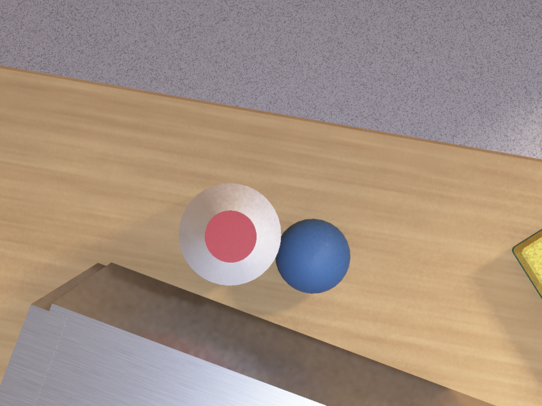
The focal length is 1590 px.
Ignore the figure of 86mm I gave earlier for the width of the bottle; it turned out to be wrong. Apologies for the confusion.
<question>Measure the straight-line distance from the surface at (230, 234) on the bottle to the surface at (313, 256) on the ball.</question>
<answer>The distance is about 127mm.</answer>
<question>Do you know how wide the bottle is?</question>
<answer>I'd say 62mm.</answer>
